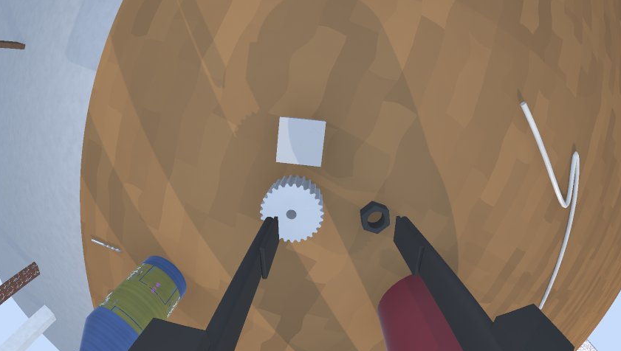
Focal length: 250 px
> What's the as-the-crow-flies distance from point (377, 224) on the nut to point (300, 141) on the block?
roughly 8 centimetres
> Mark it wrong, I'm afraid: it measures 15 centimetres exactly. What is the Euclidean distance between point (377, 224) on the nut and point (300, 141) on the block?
15 centimetres
